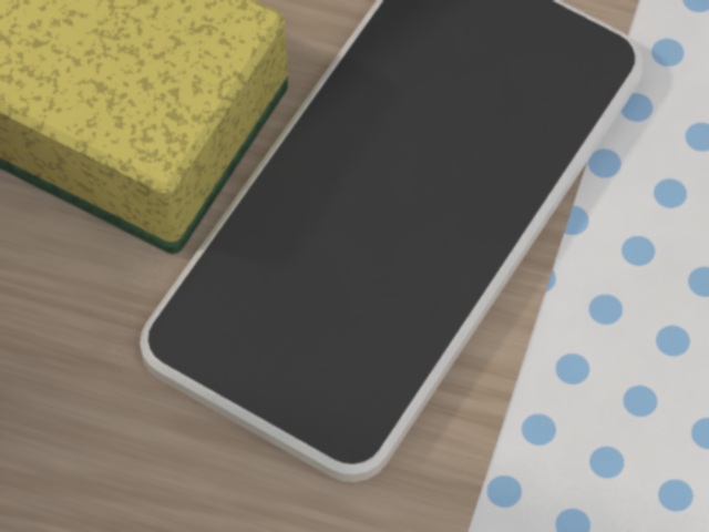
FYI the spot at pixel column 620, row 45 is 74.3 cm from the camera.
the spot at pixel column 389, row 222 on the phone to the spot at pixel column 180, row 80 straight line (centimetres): 5.7
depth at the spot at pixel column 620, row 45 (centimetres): 74.3
